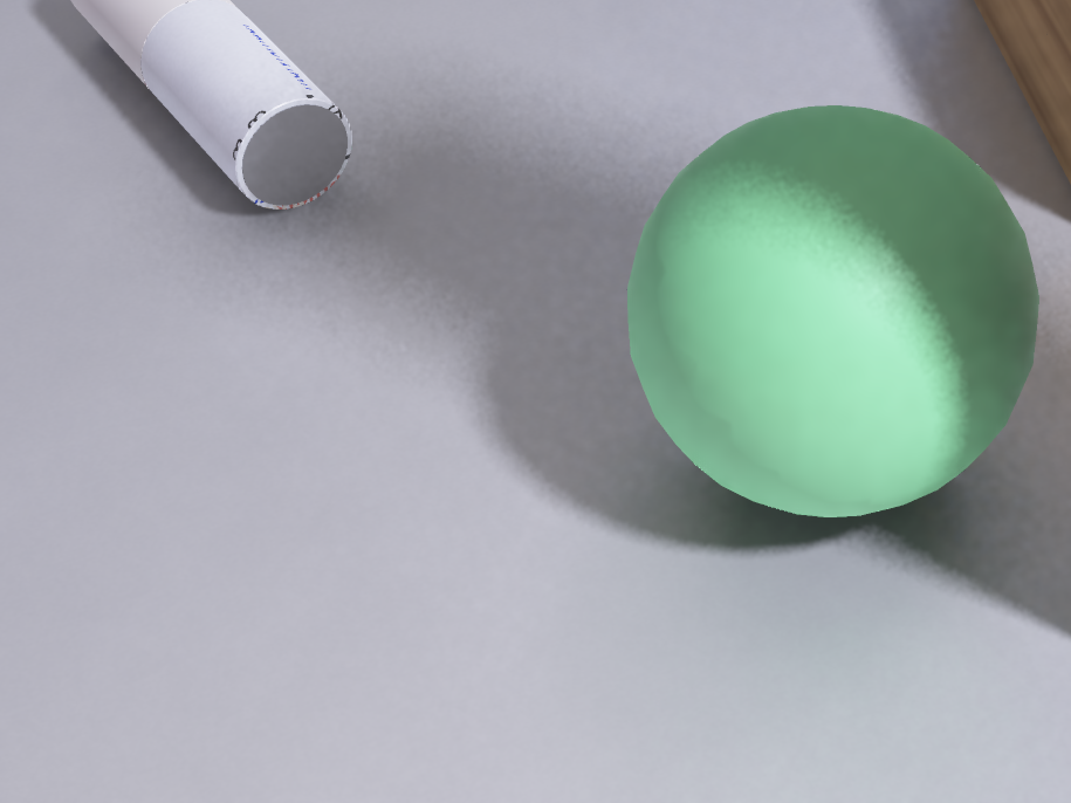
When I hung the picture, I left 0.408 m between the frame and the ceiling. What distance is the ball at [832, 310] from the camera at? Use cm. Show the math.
Real size ≈ 5.4 cm
Edges: (627, 311), (1037, 311)
Apparent size = 1037 - 627 = 410 px
Focal length ≈ 2070 px
Distance = focal length * real size / apparent size = 2070 * 5.4 / 410 = 27.3 cm
